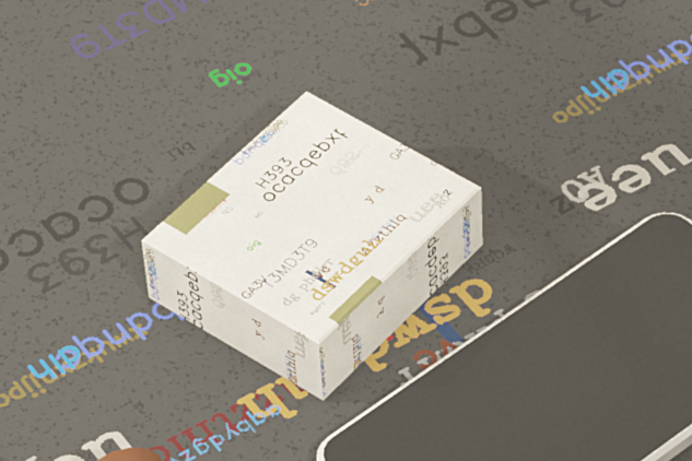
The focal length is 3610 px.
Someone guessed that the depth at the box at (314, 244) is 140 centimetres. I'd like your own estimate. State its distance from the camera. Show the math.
Real size ≈ 8.8 cm
Edge pixels: (216, 336), (408, 148)
Size in the image = √((408 − 216)² + (336 − 148)²) = 269 px
Depth = focal length × real size ÷ size in the image = 3610 × 8.8 ÷ 269 = 118.1 cm
